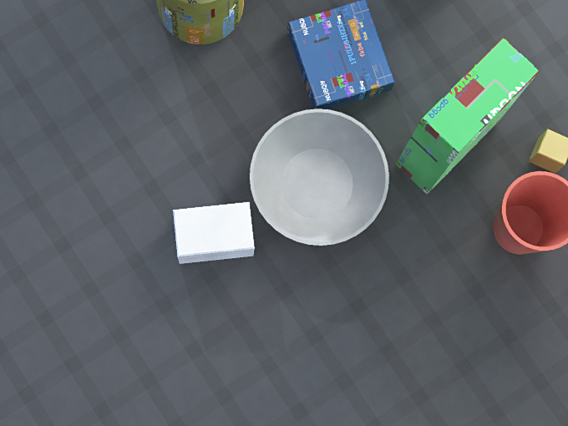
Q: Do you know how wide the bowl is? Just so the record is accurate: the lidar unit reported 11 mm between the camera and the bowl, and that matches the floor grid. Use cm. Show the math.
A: 11 mm can't be right, so I'll go by the picture.
Distance ≈ 118.4 cm
Opposite edges: (270, 128), (368, 225)
Size in pixels = √((368 − 270)² + (225 − 128)²) = 138 px
Focal length ≈ 1340 px
Real size = distance × size in pixels / focal length = 118.4 × 138 / 1340 = 12.2 cm
